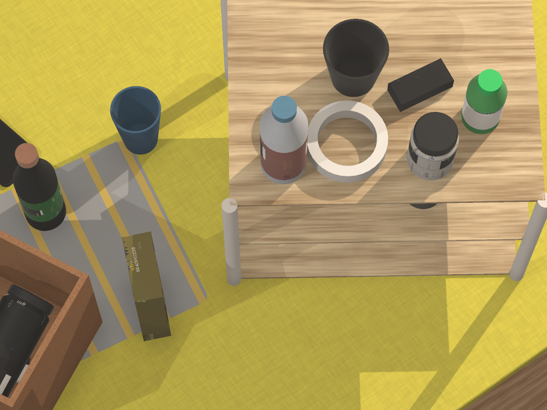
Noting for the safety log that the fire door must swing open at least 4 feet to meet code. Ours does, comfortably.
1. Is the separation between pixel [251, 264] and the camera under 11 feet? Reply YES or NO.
YES
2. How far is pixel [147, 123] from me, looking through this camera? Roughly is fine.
9 feet
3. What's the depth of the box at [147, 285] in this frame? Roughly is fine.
8 feet
